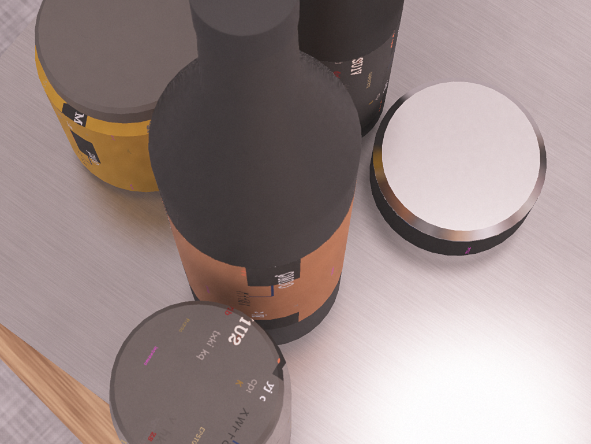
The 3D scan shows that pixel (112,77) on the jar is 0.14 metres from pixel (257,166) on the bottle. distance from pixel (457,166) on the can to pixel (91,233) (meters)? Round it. 0.17 metres
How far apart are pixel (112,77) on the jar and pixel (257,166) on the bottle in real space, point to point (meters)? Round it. 0.14 metres
